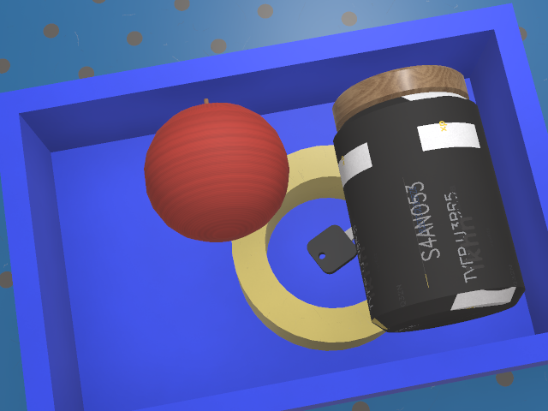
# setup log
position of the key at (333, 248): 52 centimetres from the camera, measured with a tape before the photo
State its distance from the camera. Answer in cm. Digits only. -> 52
